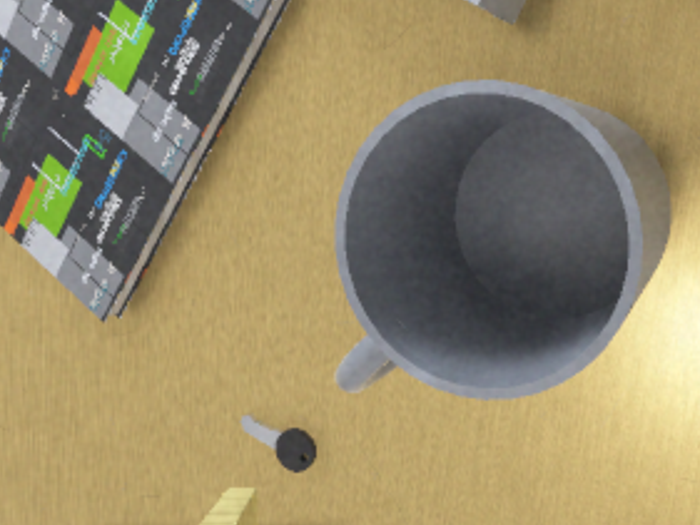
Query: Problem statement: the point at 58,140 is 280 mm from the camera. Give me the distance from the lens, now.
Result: 280 mm
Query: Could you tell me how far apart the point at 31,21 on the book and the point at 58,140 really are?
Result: 42 mm
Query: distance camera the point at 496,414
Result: 226 mm
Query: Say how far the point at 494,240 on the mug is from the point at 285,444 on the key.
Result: 104 mm
